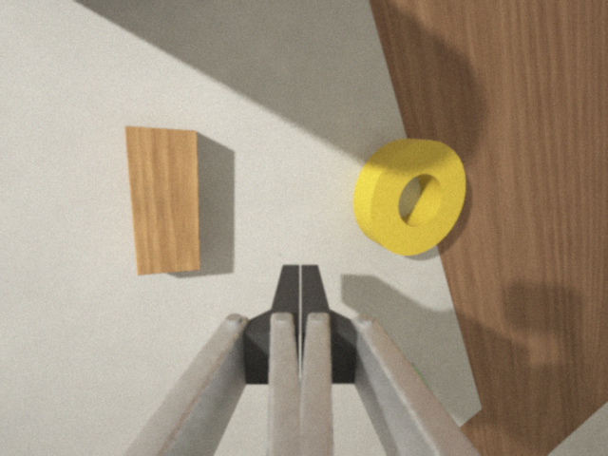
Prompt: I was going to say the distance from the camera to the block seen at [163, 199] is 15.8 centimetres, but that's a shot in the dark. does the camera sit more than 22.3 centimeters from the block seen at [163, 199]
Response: No

